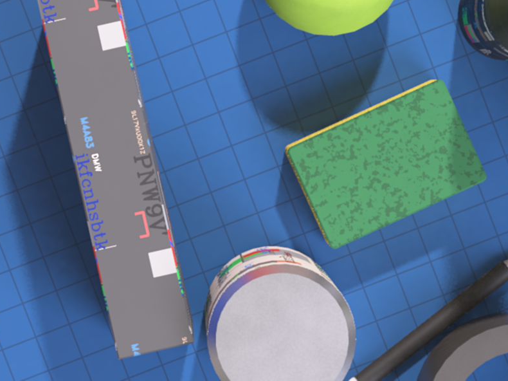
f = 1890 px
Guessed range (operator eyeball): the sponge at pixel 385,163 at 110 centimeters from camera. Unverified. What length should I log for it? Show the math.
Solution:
Depth: about 101.6 cm
Edge pixels: (306, 199), (464, 127)
Span in pixels = sqrt((464 - 306)^2 + (199 - 127)^2) = 174 px
True span = depth * span in pixels / focal length = 101.6 * 174 / 1890 = 9.4 cm
